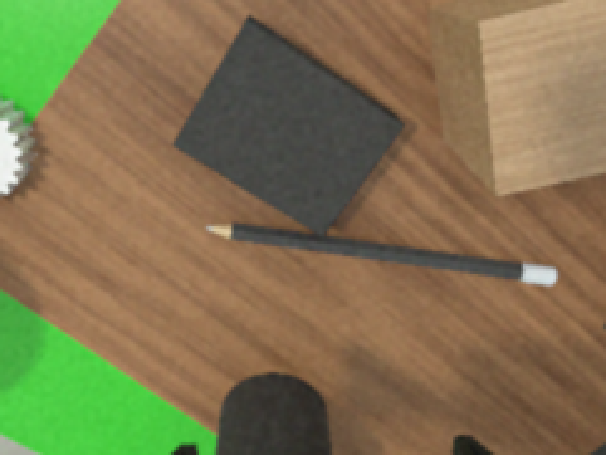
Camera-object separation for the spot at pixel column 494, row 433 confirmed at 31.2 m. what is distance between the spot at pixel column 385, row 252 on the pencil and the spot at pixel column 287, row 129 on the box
6.9cm
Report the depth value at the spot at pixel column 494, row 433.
About 31.2cm, going by the photo. Is 31.2 m a typo?
